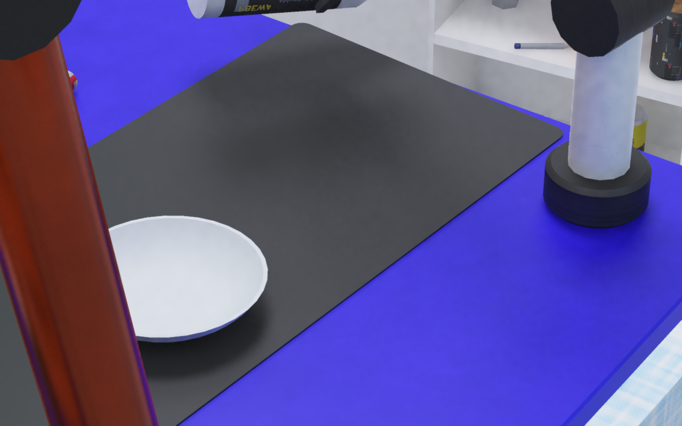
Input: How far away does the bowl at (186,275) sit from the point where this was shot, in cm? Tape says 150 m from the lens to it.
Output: That 150 m doesn't fit this picture. I'd estimate 148.7 centimeters.
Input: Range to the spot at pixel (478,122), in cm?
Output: approx. 166 centimeters
